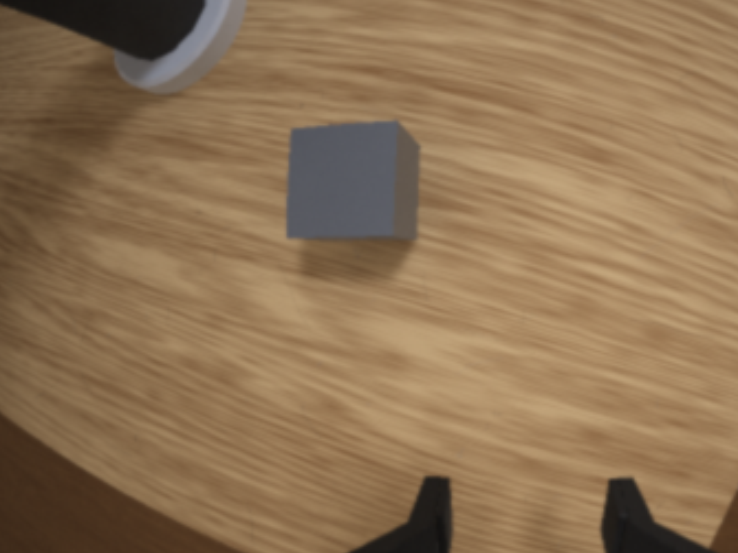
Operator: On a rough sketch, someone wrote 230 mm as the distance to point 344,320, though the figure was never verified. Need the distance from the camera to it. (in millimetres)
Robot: About 249 mm
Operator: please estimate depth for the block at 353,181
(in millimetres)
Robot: About 197 mm
